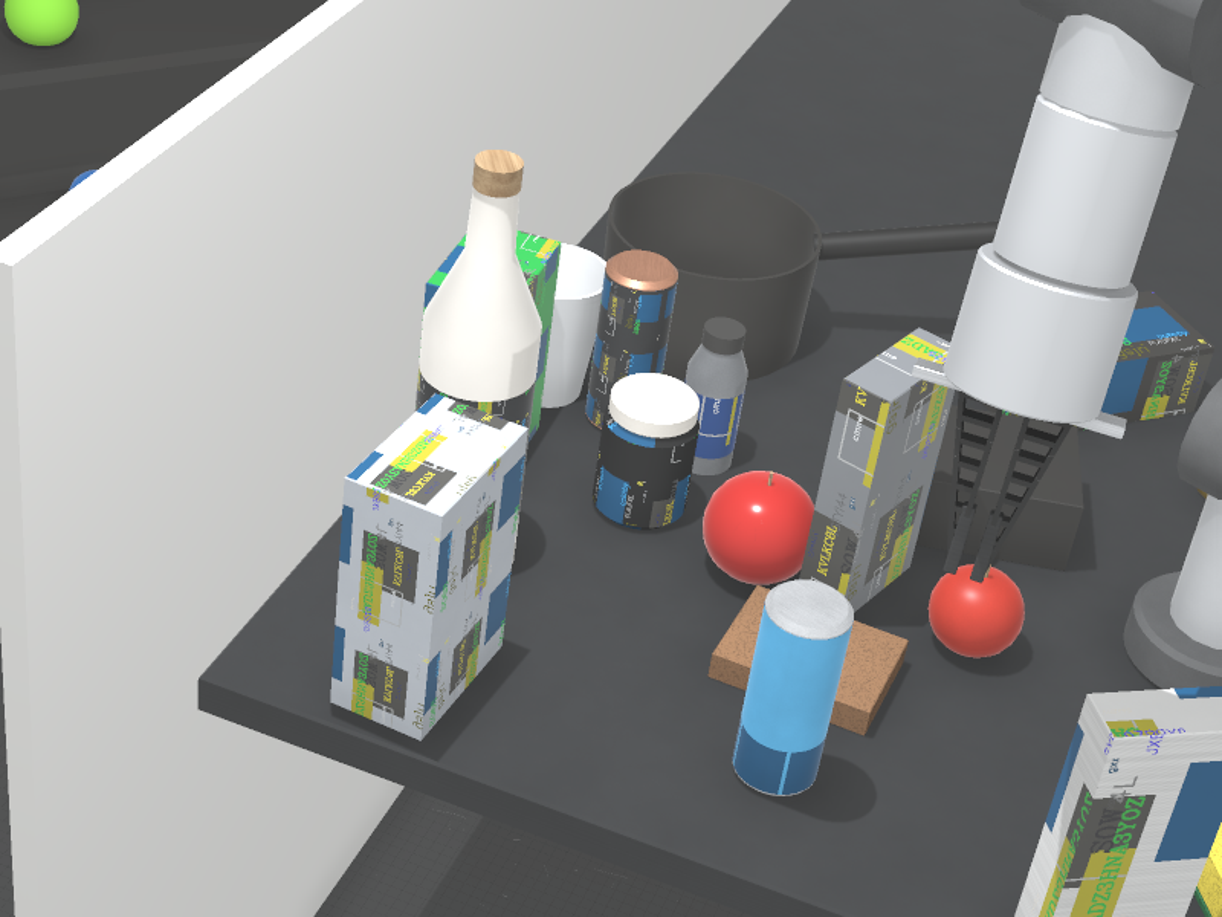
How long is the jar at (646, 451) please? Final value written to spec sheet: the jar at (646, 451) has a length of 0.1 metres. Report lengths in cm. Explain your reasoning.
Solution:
Physical size = 10.0 cm (as stated)
Answer: 10.0 cm
